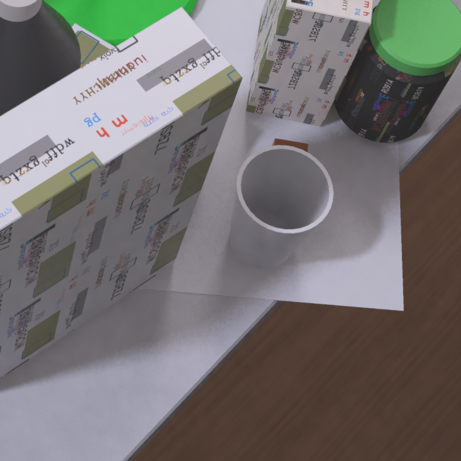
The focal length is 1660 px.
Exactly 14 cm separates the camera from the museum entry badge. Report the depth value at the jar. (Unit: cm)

about 118.4 cm

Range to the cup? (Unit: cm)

about 122.8 cm

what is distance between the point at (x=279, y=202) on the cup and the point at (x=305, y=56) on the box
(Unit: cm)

about 11 cm

